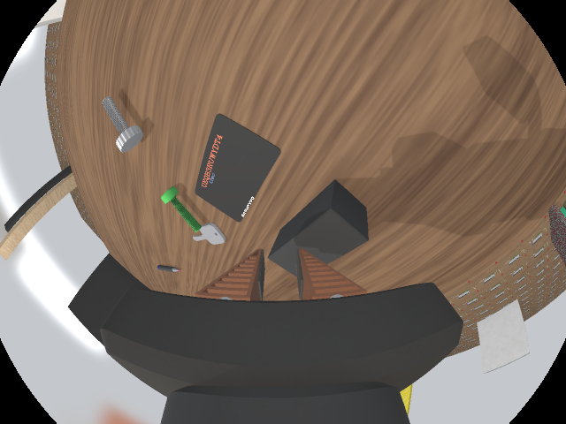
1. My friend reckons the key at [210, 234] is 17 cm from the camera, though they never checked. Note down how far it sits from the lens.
20.1 cm
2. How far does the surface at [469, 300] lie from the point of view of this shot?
96.5 cm
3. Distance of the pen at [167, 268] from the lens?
32 cm
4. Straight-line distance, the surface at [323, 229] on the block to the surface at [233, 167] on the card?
8.2 cm
